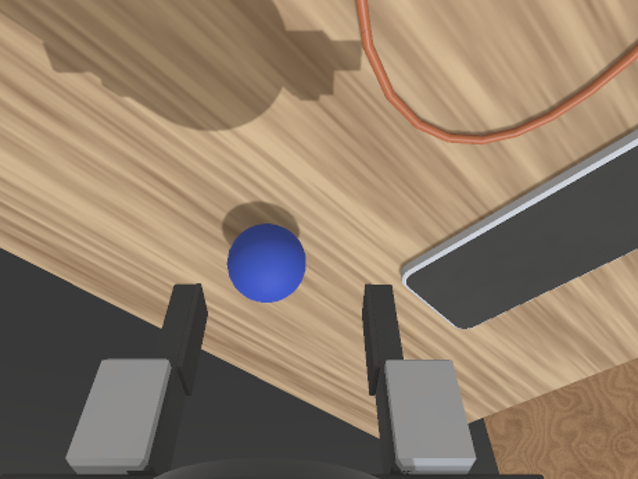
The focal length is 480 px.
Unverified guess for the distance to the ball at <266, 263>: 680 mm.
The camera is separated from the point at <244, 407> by 2214 mm.
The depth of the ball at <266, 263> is 223 mm.
